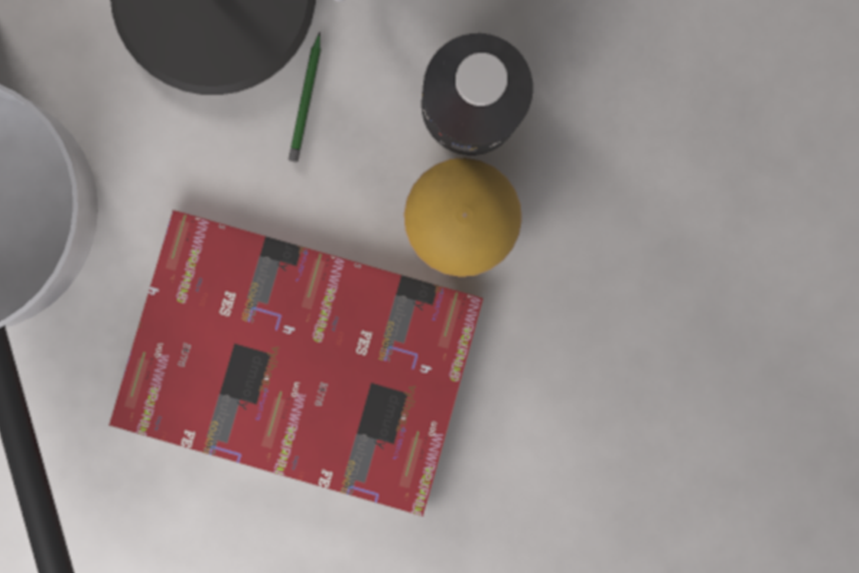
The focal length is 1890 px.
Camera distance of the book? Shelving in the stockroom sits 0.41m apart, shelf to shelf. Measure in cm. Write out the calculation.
Real size ≈ 21.8 cm
Opposite edges: (140, 318), (452, 407)
Apparent size = √((452 - 140)² + (407 - 318)²) = 324 px
Depth = focal length · real size / apparent size = 1890 · 21.8 / 324 = 127.2 cm
